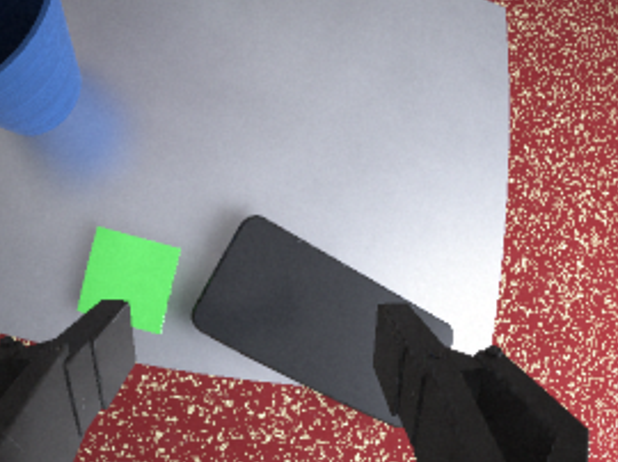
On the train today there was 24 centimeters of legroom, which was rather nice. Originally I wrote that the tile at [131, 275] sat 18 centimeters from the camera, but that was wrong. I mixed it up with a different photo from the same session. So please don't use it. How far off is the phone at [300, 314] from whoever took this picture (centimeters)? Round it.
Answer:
24 centimeters
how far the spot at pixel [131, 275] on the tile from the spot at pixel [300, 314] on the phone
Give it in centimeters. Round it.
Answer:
9 centimeters
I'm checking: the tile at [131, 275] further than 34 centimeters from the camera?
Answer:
no
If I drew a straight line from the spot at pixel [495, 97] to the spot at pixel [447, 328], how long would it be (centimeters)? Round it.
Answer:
16 centimeters
